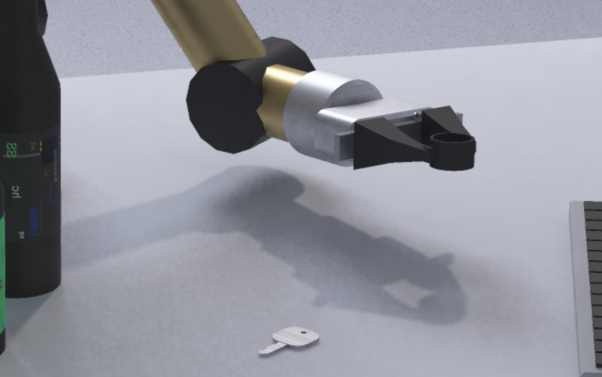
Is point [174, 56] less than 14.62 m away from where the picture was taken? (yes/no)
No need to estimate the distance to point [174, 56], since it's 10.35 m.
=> Yes
